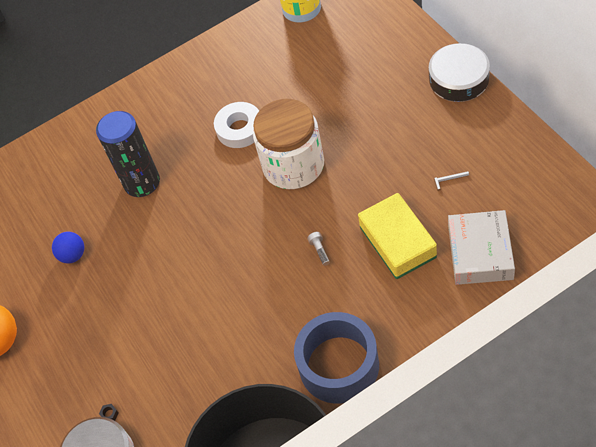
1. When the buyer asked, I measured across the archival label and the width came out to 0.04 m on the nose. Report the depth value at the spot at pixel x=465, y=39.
1.736 m
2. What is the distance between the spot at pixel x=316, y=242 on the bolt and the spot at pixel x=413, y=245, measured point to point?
0.129 m
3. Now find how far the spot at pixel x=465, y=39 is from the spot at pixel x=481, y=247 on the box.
0.624 m
